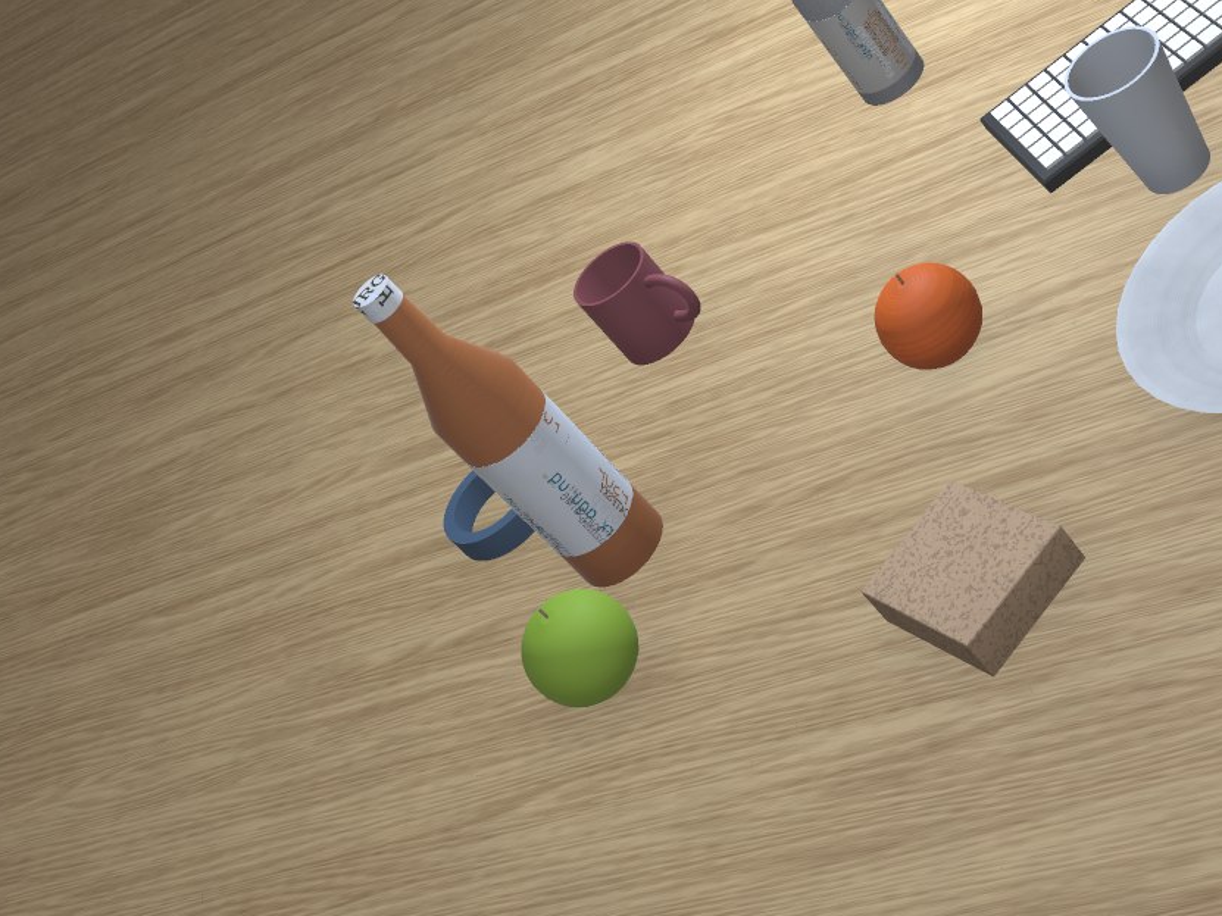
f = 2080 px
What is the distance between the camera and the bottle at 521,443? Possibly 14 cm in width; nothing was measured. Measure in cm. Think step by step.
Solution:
Real size: about 7.4 cm
Edge pixels: (465, 462), (539, 388)
Size in pixels = sqrt((539 - 465)^2 + (462 - 388)^2) = 105 px
Depth = focal length * real size / size in pixels = 2080 * 7.4 / 105 = 146.6 cm
